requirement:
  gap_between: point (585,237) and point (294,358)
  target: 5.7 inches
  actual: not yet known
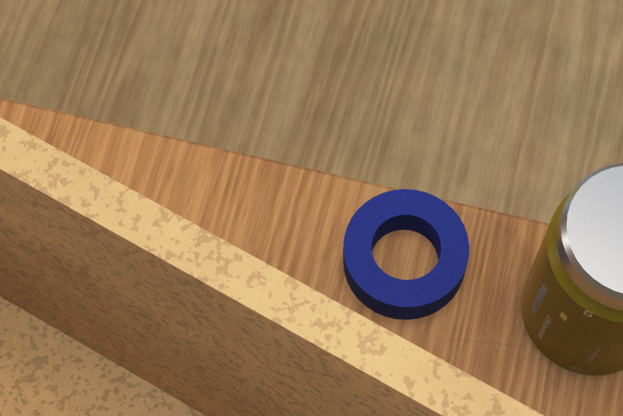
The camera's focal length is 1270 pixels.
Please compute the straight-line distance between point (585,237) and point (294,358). ~6.2 inches
